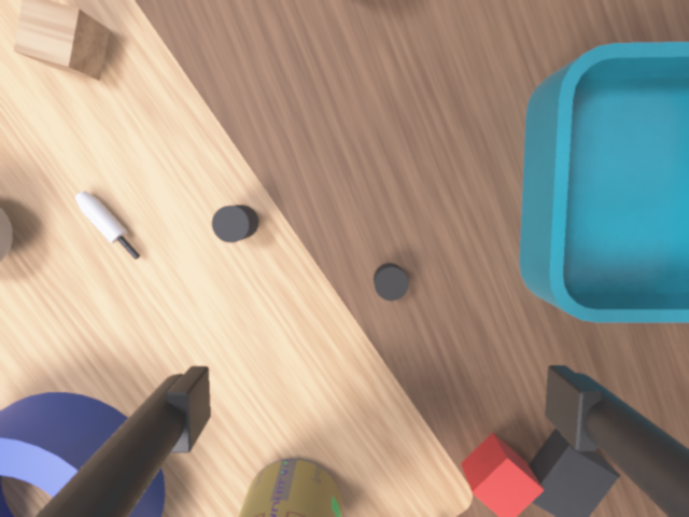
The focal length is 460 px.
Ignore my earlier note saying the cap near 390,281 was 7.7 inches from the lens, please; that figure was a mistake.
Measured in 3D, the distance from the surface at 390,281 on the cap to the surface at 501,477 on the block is 4.4 inches.
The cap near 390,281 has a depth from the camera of 8.8 inches.
